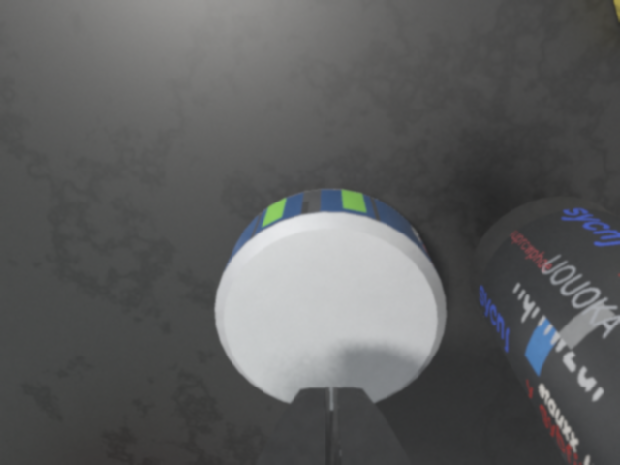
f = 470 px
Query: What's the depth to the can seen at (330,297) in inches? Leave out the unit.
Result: 6.5
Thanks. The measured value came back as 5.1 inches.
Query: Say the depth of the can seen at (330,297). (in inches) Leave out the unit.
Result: 5.1
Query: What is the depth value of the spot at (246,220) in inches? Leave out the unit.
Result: 5.9
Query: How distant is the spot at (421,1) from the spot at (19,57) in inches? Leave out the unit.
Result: 4.5
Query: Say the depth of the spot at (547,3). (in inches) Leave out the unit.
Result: 4.9
